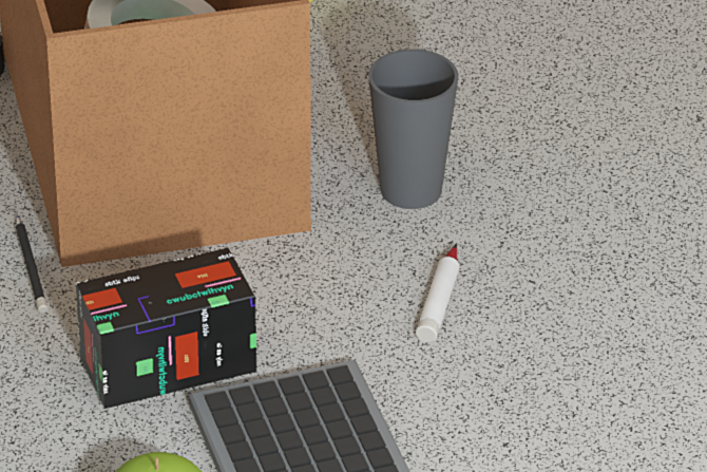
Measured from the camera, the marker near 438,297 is 2.6 m away.
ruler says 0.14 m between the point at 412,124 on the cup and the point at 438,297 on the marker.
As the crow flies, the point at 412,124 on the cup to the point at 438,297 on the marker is 0.14 m.
